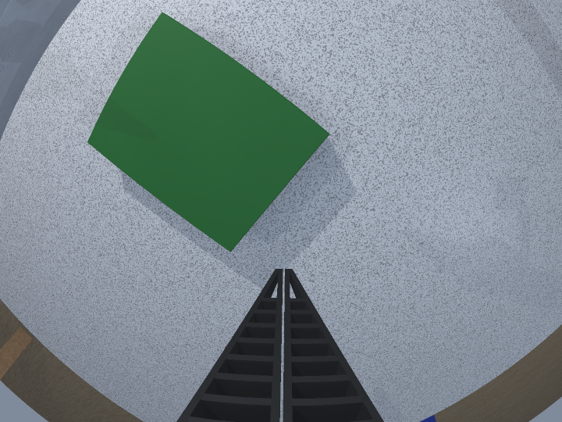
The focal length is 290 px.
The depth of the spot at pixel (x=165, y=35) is 20.3 cm.
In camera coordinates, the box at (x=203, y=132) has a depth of 23.5 cm.
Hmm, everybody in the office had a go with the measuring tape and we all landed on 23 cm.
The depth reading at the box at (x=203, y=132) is 23 cm.
